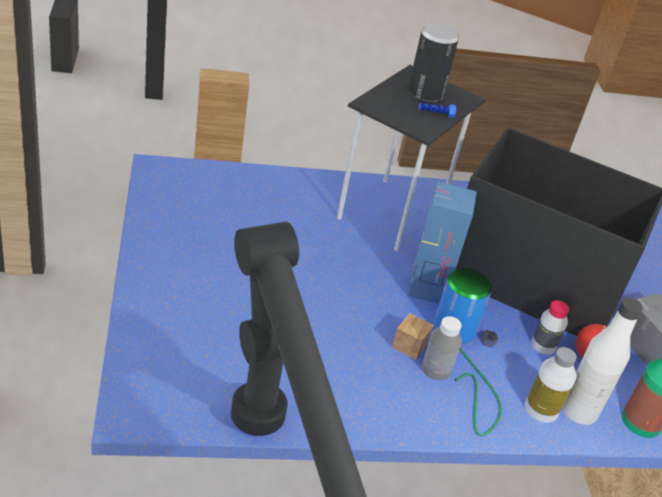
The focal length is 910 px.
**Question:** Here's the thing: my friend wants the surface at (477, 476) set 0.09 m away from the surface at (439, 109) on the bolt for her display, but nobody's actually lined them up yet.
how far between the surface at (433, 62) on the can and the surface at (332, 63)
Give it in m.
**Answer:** approximately 2.56 m

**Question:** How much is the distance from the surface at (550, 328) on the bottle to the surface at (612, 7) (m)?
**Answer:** approximately 3.15 m

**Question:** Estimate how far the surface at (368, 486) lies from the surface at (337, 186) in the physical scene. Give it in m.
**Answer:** approximately 0.91 m

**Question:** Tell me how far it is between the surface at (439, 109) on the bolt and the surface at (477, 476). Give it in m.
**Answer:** approximately 1.22 m

